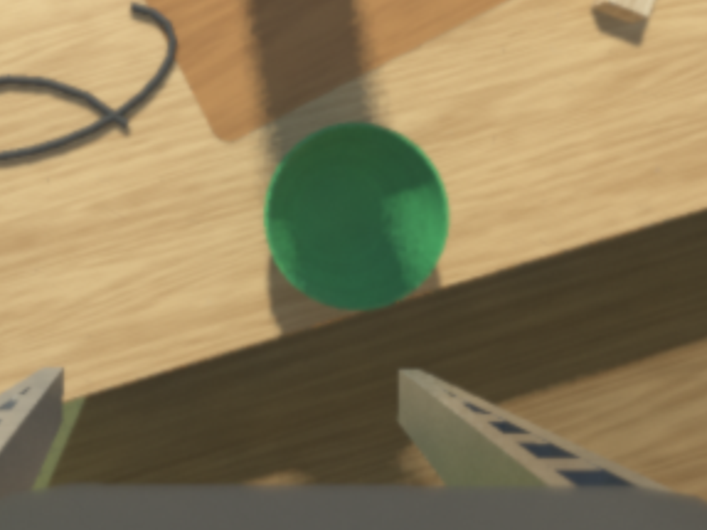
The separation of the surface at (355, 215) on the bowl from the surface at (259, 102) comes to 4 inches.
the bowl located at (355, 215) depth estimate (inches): 17
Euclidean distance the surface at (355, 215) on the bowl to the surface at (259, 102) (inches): 4
